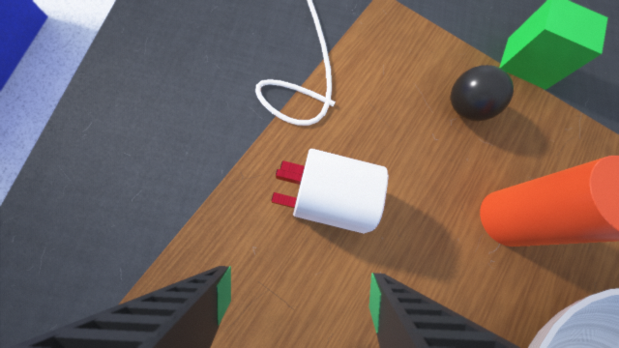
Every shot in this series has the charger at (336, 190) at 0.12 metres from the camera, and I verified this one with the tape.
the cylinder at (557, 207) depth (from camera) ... 0.114 metres.
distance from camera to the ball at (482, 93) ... 0.15 metres.
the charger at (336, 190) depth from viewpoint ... 0.12 metres.
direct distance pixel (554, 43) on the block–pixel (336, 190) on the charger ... 0.157 metres.
